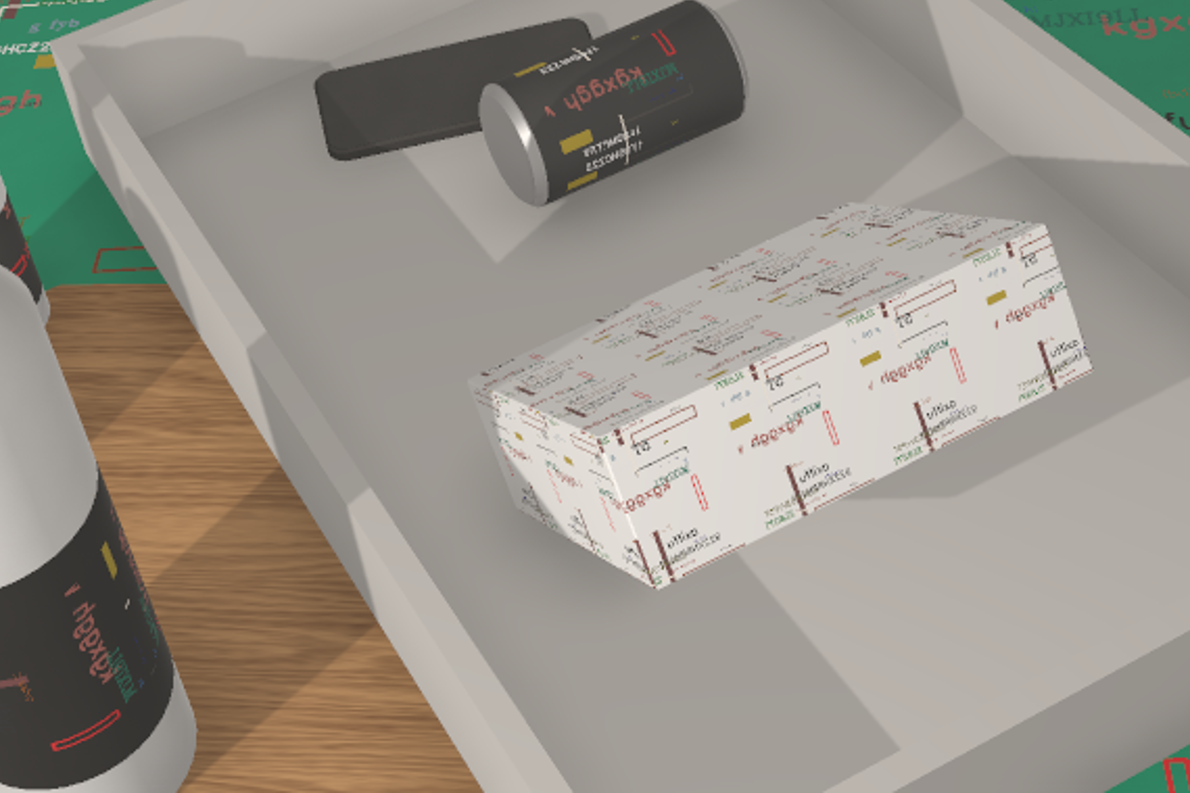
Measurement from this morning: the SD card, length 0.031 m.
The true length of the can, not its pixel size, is 0.132 m.
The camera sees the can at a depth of 1.001 m.
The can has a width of 0.063 m.
